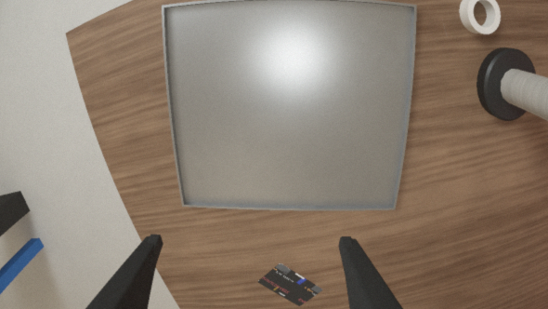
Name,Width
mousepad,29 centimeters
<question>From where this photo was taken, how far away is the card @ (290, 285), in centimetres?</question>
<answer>43.2</answer>
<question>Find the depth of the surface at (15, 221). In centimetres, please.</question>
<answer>135.6</answer>
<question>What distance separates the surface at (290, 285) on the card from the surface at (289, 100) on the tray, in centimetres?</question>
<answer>27.4</answer>
